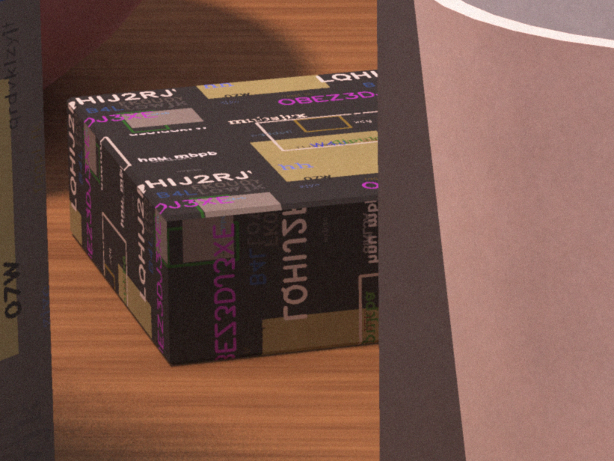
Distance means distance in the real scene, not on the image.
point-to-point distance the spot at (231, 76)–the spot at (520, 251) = 38.4 cm
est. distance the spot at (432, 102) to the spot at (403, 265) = 8.6 cm
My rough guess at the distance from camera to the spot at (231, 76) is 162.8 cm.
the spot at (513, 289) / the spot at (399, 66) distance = 8.9 cm
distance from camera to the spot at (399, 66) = 59.2 cm
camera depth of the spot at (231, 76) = 88.6 cm
